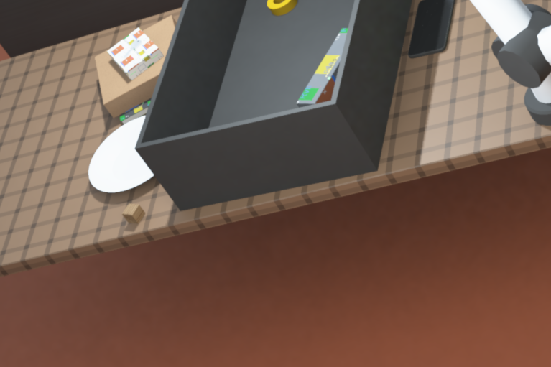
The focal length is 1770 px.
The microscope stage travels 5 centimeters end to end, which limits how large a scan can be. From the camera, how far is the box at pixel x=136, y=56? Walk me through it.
True size ≈ 8.2 cm
Opposite edges: (119, 65), (152, 41)
Apparent size = √((152 − 119)² + (65 − 41)²) = 41 px
Depth = focal length × true size ÷ apparent size = 1770 × 8.2 ÷ 41 = 354.0 cm
